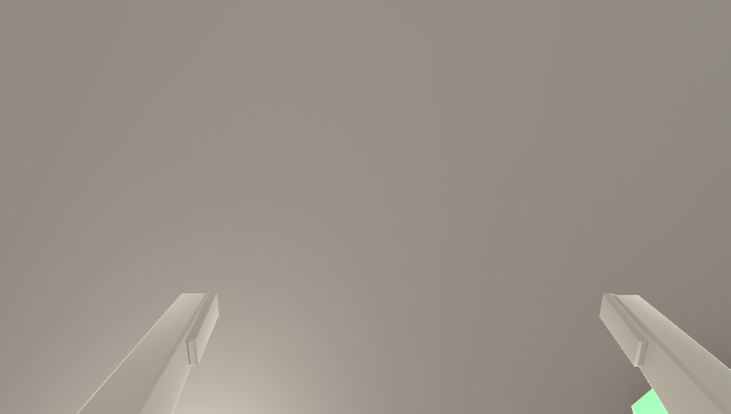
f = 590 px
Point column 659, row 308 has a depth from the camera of 15.4 cm.
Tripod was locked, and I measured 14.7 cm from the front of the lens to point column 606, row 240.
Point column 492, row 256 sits 14.8 cm from the camera.
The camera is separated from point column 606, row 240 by 14.7 cm.
